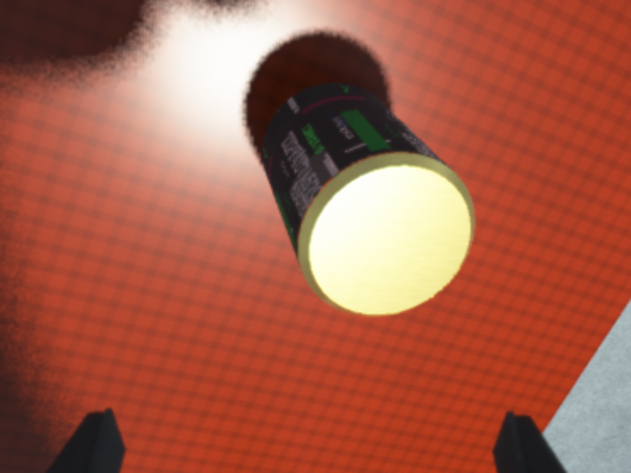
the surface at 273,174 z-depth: 306 mm
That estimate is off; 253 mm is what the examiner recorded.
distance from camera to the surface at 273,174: 253 mm
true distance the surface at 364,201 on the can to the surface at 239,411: 189 mm
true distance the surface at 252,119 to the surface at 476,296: 157 mm
